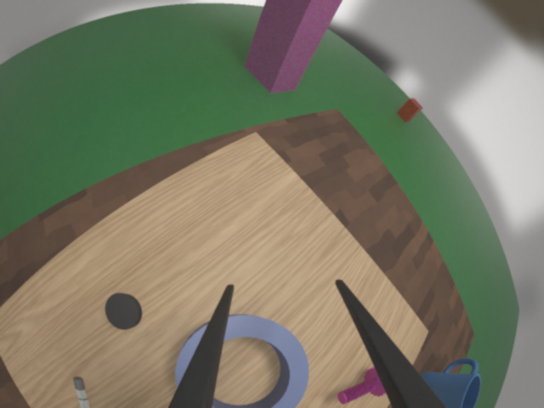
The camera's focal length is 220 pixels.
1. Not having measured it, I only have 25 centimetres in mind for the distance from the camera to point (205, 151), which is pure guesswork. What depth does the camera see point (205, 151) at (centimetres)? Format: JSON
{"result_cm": 24.4}
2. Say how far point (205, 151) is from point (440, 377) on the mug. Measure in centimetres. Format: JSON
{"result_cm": 44}
